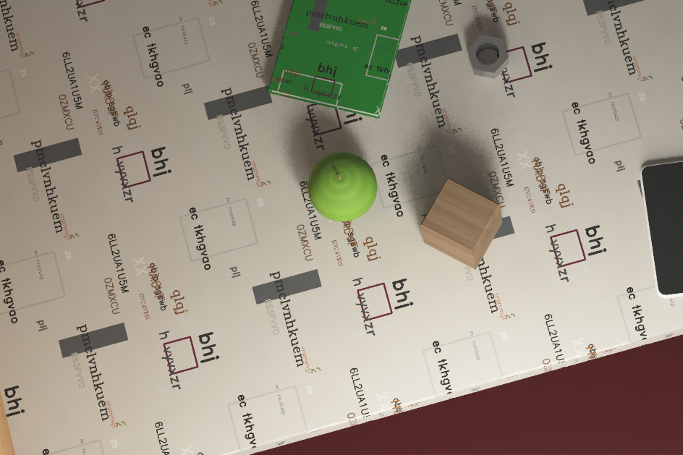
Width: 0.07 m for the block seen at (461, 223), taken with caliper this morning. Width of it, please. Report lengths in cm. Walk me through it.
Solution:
Physical span = 7.0 cm (given)
Answer: 7.0 cm
